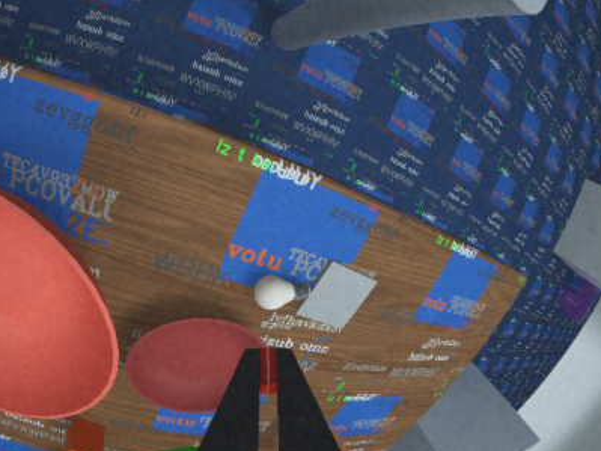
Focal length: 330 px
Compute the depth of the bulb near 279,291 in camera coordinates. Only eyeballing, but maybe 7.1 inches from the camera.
About 8.2 inches
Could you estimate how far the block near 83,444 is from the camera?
About 8.2 inches
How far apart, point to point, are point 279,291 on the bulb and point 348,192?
About 3.1 inches
